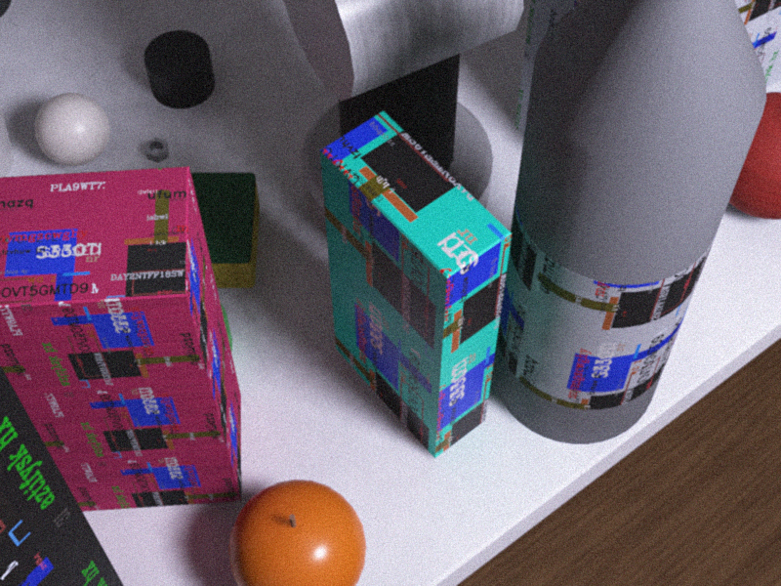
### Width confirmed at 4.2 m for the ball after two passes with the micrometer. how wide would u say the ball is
Roughly 4.2 cm. The 4.2 m figure must have the wrong number or unit.

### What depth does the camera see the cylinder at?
74.5 cm

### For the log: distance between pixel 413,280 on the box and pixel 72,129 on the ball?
28 cm

